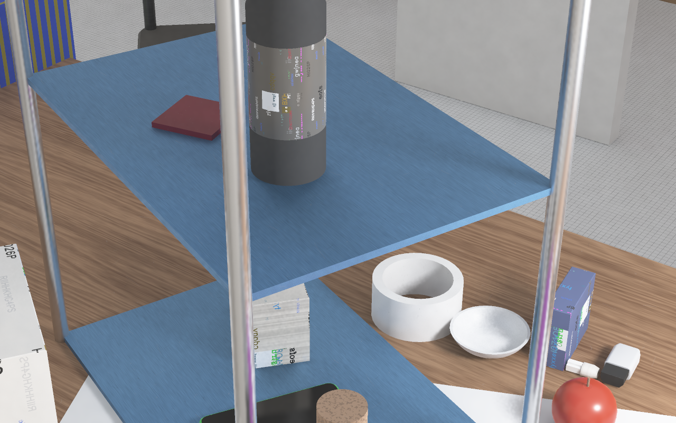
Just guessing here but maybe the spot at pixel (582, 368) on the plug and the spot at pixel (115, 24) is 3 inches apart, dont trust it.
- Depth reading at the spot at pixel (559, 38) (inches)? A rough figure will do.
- Approximately 129 inches
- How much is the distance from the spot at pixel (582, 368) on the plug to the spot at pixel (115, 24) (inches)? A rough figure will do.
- Approximately 123 inches
